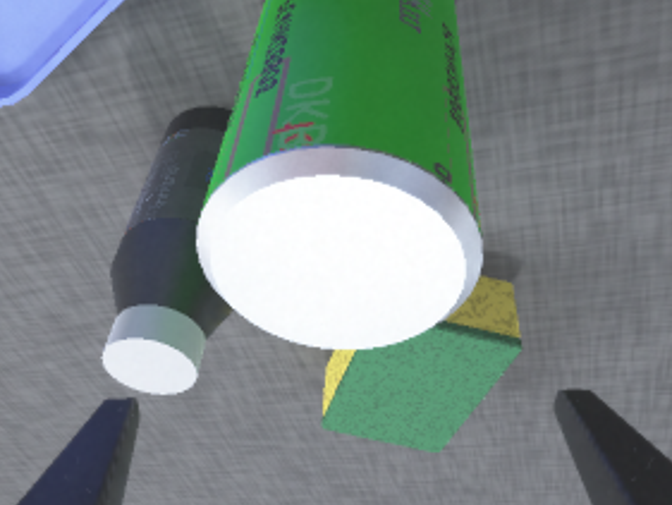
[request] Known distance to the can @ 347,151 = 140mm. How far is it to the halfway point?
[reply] 70mm
